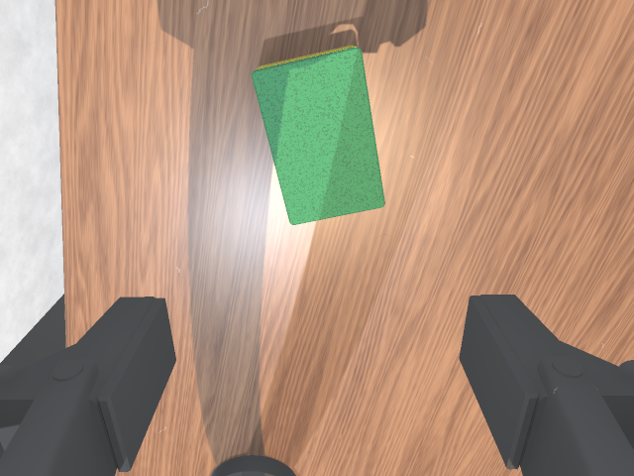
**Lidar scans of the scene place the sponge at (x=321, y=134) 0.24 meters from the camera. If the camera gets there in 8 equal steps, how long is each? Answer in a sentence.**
That would be 0.03 meters.

